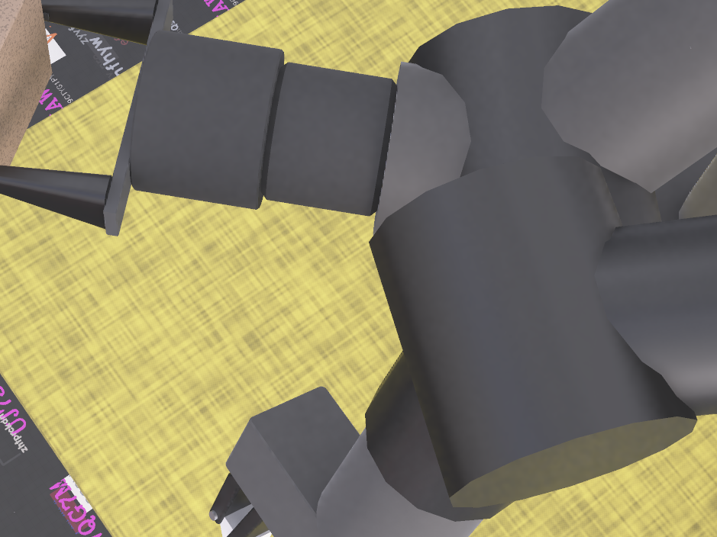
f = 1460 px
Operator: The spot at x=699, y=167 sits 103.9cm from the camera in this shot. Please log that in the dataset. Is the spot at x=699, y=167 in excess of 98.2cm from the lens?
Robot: Yes.
